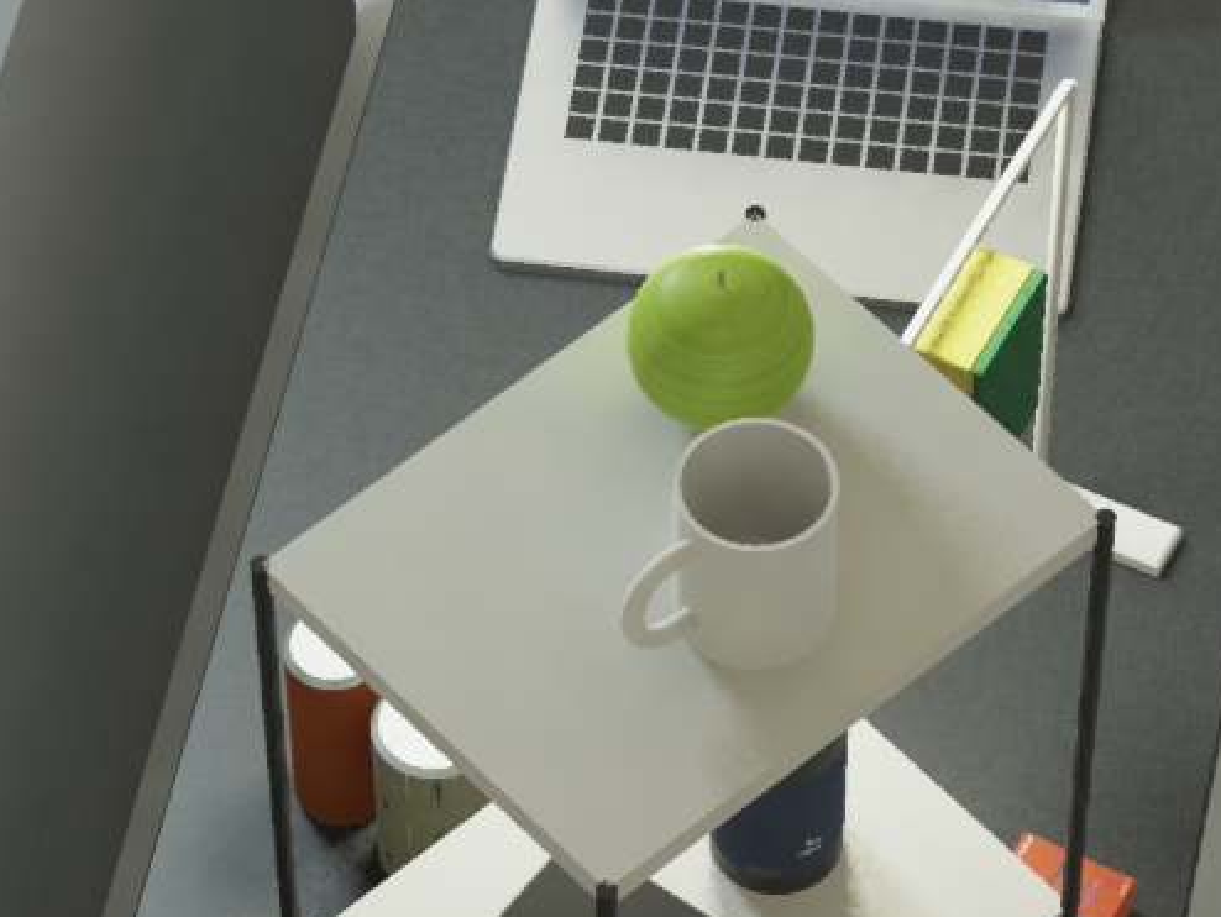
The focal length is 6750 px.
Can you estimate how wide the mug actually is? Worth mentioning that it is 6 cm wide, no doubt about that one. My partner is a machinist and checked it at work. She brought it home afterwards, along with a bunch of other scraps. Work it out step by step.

Actual size ≈ 6.0 cm (from the question)
No estimate is needed, so the answer is 6.0 cm.
